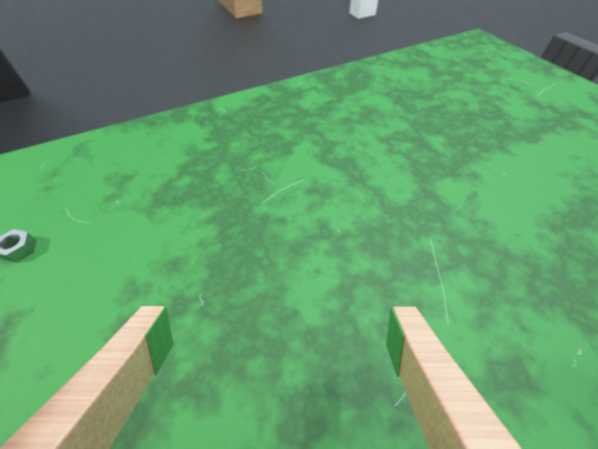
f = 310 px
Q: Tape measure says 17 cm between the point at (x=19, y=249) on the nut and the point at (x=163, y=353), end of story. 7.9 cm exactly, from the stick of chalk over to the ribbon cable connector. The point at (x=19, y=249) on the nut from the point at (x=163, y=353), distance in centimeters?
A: 17 cm
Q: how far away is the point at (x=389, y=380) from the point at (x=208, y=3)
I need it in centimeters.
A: around 270.3 cm
